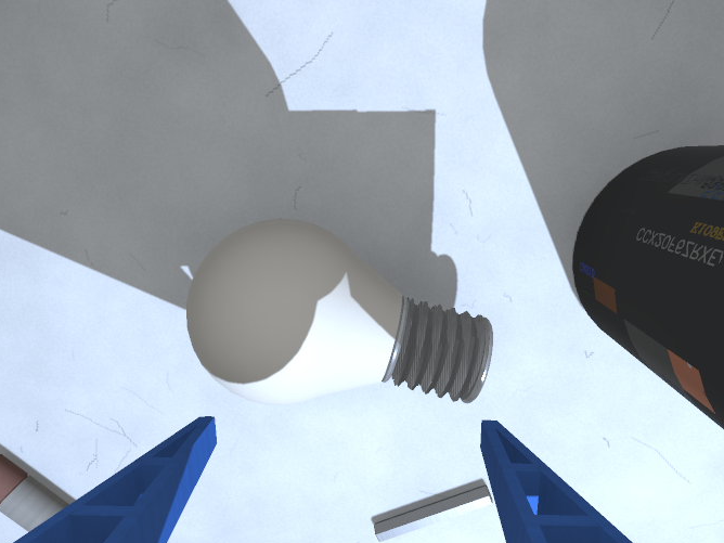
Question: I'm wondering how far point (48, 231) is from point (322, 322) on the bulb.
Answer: 4.3 inches

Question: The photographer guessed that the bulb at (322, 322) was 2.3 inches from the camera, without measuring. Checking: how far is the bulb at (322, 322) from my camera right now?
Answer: 4.6 inches

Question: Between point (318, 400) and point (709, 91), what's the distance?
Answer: 6.2 inches

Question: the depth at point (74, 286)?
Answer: 6.6 inches

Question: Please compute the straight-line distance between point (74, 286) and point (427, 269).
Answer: 4.7 inches

